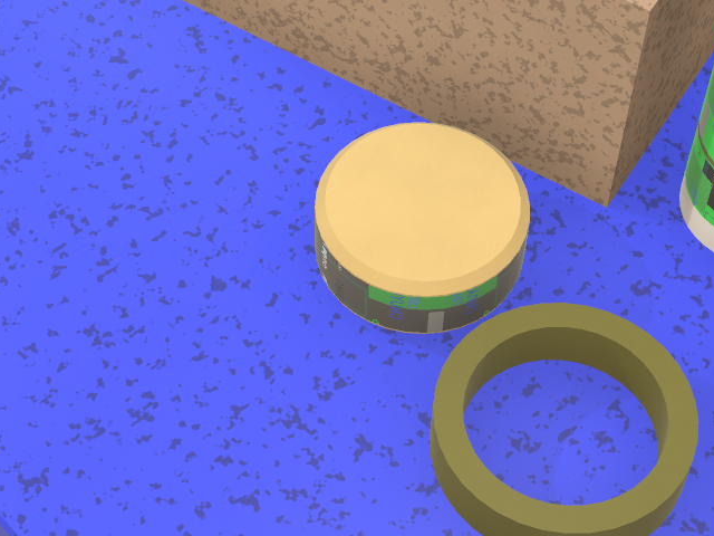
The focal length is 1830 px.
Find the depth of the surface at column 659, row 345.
69.8 centimetres
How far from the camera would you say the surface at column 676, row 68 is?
75.8 centimetres
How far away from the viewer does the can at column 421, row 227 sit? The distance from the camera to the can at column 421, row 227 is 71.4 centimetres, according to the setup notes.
71.4 centimetres
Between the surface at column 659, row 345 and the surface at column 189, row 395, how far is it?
18.1 centimetres
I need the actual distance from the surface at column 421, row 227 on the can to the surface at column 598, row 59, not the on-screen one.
9.3 centimetres
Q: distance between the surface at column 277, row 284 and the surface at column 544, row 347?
11.1 centimetres
